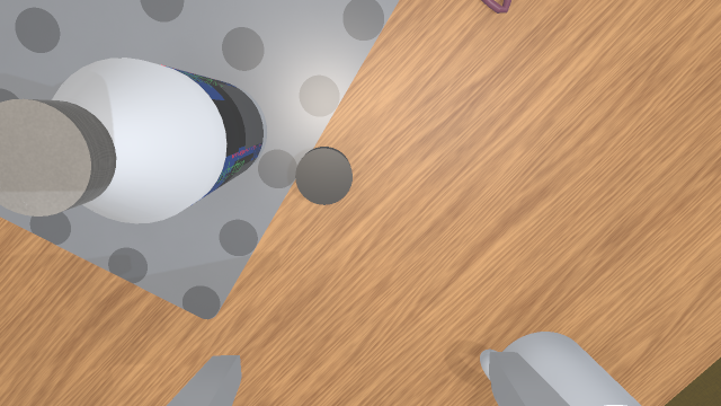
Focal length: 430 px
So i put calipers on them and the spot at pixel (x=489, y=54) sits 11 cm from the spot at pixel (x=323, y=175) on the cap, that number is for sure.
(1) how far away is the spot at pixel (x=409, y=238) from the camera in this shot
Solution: about 25.1 cm
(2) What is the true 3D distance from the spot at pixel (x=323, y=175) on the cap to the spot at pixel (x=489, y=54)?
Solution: 11 cm
